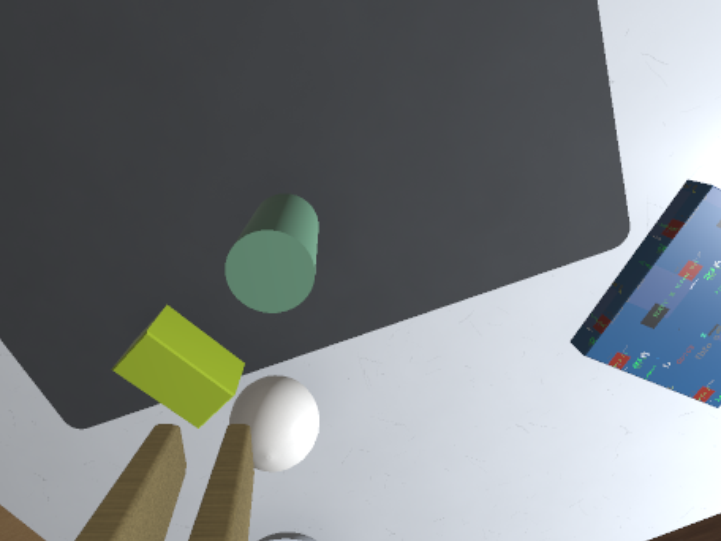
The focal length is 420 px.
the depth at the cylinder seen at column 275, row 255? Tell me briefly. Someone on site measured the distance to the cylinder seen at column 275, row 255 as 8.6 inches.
That's 8.6 inches.
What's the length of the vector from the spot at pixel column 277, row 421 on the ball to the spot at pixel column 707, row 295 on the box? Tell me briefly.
I get 12.8 inches.
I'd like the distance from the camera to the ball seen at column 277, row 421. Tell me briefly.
The depth is 11.7 inches.
